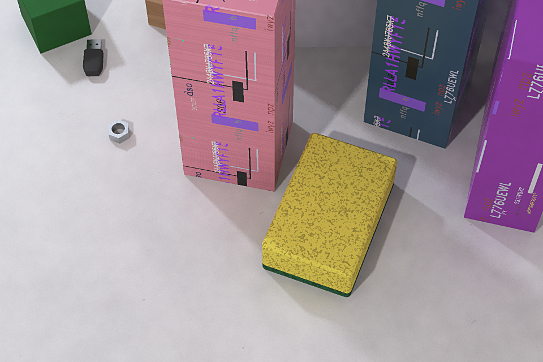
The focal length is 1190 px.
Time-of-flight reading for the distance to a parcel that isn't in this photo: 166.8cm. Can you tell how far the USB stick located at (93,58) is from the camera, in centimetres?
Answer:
98.9cm
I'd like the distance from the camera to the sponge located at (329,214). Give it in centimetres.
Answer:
88cm
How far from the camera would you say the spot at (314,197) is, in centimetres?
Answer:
88.7cm
